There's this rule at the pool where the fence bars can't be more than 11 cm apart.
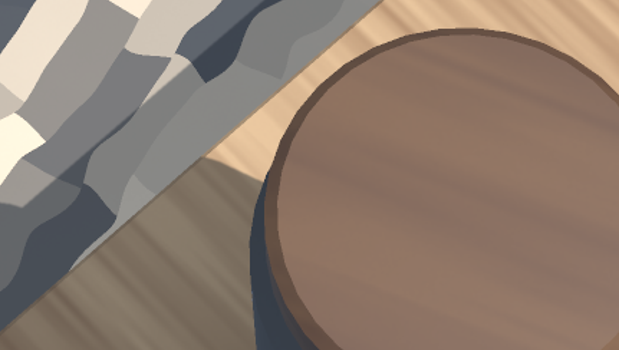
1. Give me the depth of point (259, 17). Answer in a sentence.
The z-distance from the camera to point (259, 17) is 62 cm.
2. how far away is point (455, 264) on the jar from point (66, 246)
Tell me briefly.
Straight-line distance, point (455, 264) on the jar to point (66, 246): 28 cm.
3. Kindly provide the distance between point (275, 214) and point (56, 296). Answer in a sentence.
The Euclidean distance from point (275, 214) to point (56, 296) measures 15 cm.
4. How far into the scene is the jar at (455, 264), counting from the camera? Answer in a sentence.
The camera is separated from the jar at (455, 264) by 34 cm.
